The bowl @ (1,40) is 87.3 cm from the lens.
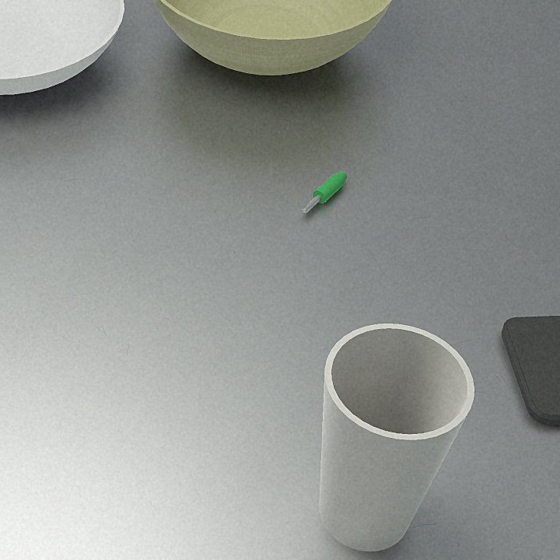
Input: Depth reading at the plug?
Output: Approx. 74.6 cm
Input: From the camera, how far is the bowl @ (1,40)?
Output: 87.3 cm
